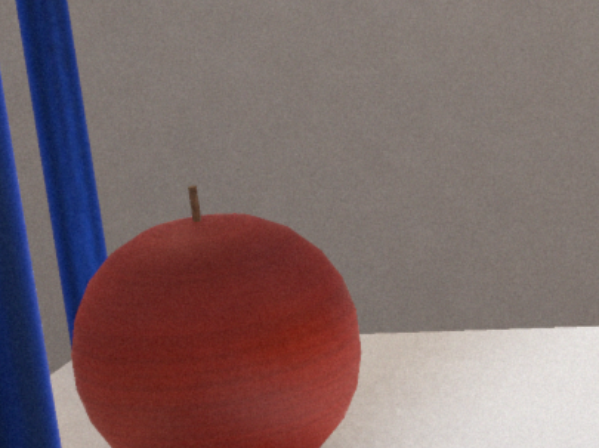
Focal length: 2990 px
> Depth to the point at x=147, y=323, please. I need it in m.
0.833m
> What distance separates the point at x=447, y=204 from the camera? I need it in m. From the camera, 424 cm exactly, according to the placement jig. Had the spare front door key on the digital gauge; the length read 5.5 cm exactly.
4.24m
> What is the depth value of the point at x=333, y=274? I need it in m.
0.888m
